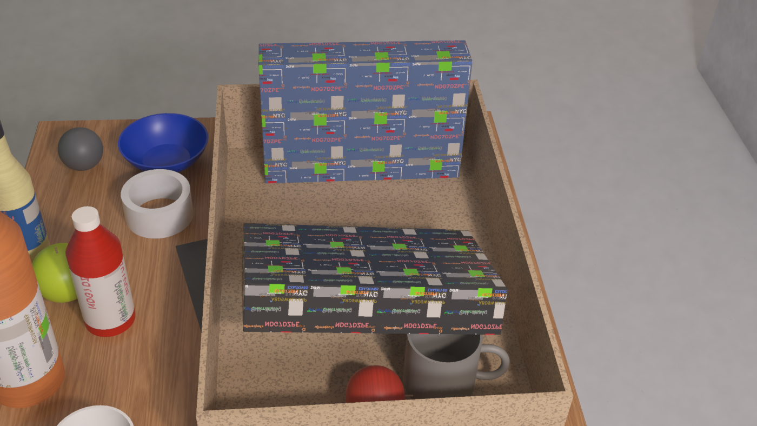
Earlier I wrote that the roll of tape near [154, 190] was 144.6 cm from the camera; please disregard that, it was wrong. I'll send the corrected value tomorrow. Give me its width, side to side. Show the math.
Depth ≈ 128.4 cm
Endpoints: (123, 208), (191, 199)
Span in the image = √((191 - 123)² + (208 - 199)²) = 69 px
Focal length ≈ 910 px
True span = depth × span in the image / focal length = 128.4 × 69 / 910 = 9.7 cm
